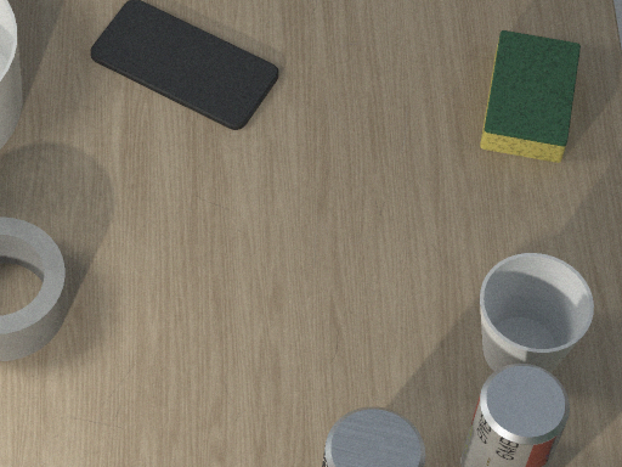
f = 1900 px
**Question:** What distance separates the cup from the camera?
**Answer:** 5.1 feet

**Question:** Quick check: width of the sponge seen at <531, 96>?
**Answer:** 0.2 feet

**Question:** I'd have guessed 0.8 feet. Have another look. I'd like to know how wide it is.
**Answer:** 0.2 feet

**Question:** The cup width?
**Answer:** 0.3 feet

